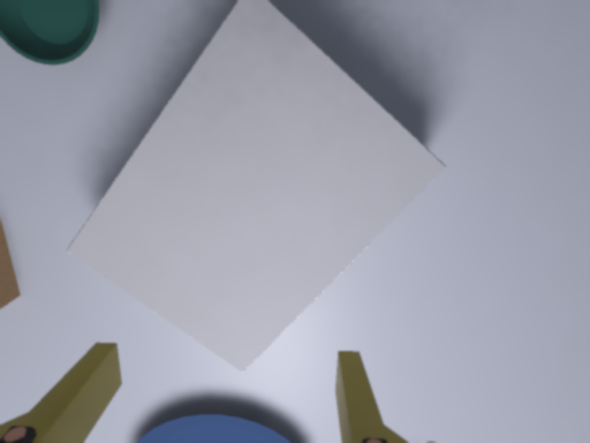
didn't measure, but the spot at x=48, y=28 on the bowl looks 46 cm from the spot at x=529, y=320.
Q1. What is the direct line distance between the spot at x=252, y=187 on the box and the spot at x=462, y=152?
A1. 16 cm or so.

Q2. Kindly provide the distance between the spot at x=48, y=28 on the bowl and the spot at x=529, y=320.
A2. Looks like 45 cm.

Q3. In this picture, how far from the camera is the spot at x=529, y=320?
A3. About 33 cm.

